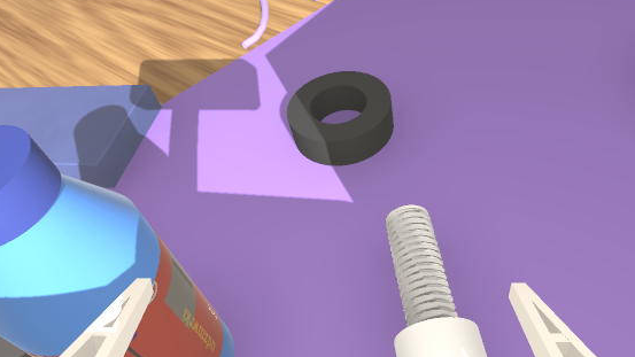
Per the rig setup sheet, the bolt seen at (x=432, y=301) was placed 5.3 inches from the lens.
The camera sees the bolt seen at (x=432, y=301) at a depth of 5.3 inches.
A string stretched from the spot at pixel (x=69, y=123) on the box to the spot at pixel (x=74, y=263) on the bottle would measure 6 inches.
